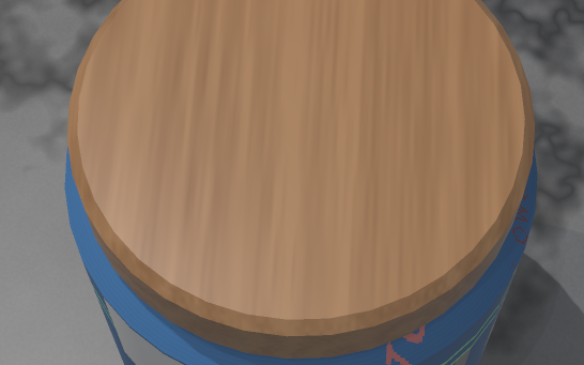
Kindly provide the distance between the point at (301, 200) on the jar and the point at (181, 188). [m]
I get 0.02 metres.

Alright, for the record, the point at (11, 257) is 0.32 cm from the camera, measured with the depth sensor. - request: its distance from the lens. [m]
Roughly 0.32 metres. The 0.32 cm figure must have the wrong number or unit.

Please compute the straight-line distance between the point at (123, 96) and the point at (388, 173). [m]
Roughly 0.05 metres.

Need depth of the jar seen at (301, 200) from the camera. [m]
Close to 0.21 metres.

